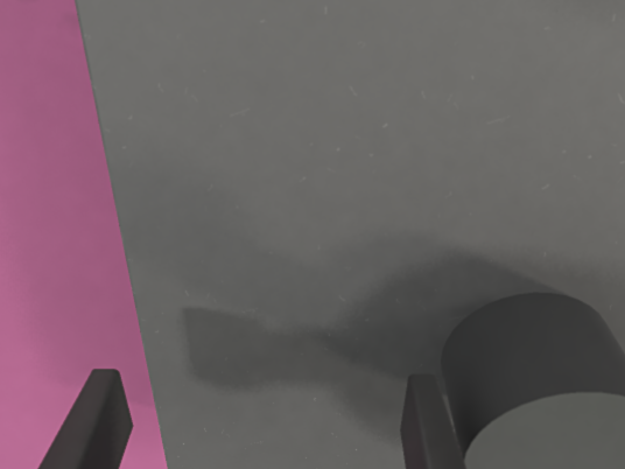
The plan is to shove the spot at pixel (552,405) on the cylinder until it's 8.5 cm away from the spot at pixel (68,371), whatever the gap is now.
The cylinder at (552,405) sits 10.8 cm from the camera.
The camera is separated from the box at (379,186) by 11.7 cm.
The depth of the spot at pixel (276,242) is 12.5 cm.
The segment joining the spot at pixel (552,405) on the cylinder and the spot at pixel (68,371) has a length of 19.7 cm.
